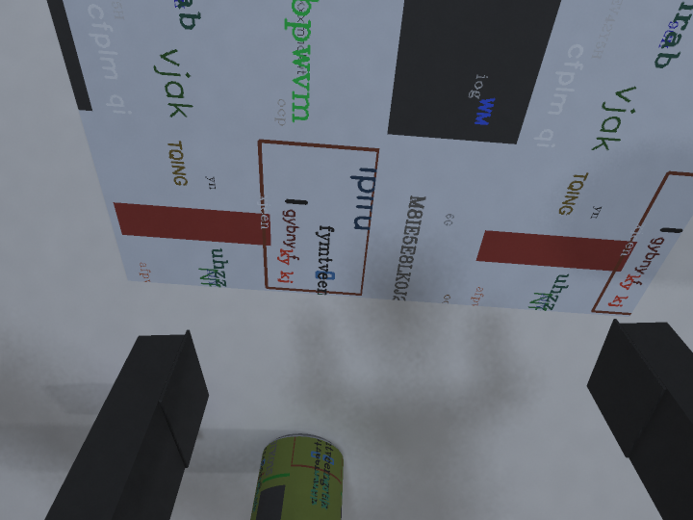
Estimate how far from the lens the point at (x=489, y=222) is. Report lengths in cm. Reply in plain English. Close to 23.8 cm.
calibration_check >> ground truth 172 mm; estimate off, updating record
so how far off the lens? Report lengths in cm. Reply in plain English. The camera is 17.2 cm from the point at (x=489, y=222).
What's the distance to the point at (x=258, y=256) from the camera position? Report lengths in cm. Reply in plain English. The depth is 18.5 cm.
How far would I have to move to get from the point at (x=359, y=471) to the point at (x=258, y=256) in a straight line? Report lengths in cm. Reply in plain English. 17.1 cm
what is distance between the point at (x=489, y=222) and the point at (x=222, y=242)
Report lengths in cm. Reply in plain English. I get 10.2 cm.
